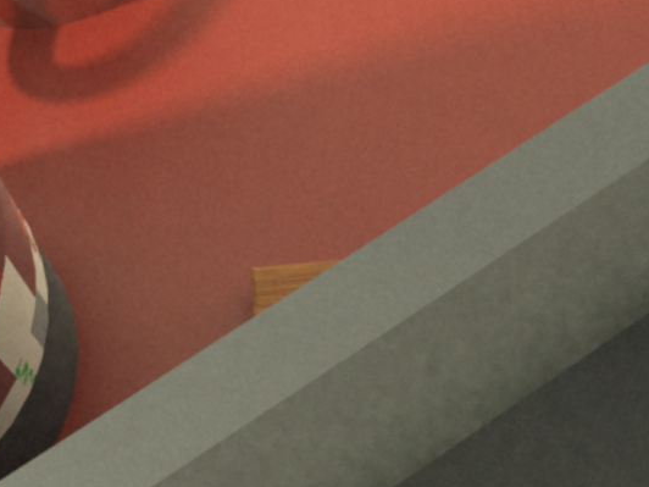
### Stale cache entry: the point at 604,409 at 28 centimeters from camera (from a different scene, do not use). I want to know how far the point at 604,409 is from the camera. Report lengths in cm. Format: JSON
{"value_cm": 31.8}

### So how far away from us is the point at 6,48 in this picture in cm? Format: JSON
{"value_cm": 35.1}

